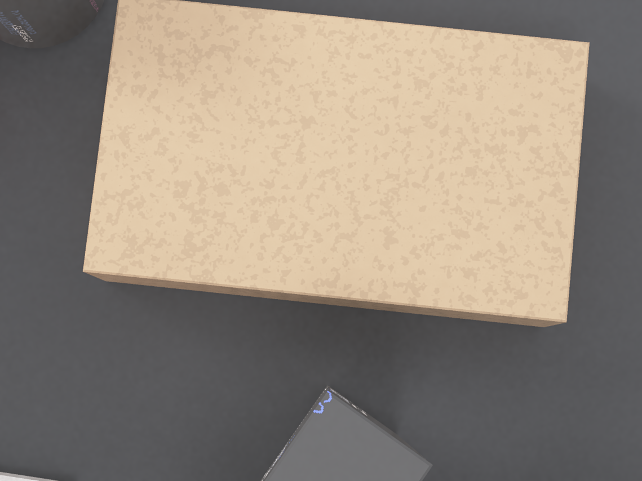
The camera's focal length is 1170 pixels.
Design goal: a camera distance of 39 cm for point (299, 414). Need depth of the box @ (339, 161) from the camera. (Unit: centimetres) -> 46 cm
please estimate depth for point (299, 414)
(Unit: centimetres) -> 49.7 cm
